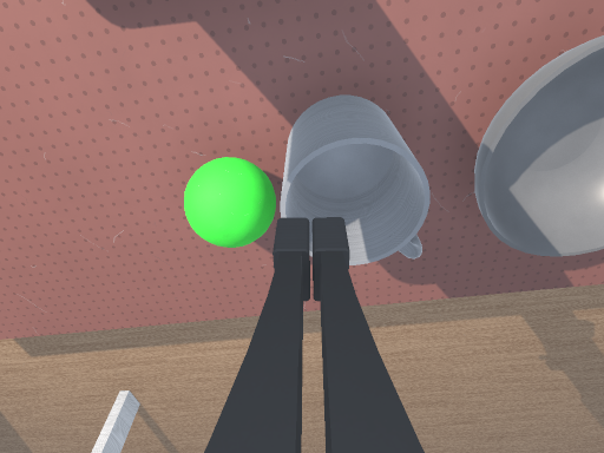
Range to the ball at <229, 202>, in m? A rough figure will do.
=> approximately 0.22 metres
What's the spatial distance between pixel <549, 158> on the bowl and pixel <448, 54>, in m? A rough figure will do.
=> approximately 0.12 metres
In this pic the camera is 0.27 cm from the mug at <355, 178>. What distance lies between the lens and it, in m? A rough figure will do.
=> 0.27 cm can't be right. It looks like about 0.27 metres.
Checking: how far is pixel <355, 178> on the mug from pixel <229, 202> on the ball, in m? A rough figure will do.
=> approximately 0.11 metres
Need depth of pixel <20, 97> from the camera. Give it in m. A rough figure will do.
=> approximately 0.24 metres
